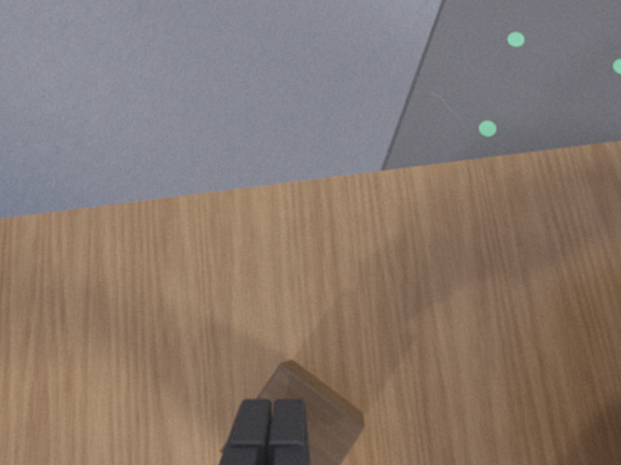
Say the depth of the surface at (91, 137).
The depth is 48.3 inches.
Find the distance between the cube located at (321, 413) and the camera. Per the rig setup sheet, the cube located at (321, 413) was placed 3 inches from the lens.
I'll go with the given 3 inches.
